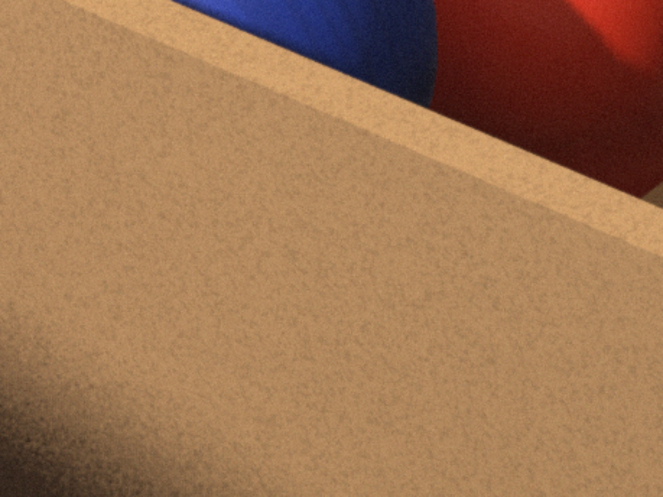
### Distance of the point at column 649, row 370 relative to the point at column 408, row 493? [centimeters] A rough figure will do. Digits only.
6

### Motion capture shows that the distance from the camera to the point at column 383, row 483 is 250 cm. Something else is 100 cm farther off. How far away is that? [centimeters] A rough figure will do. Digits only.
350

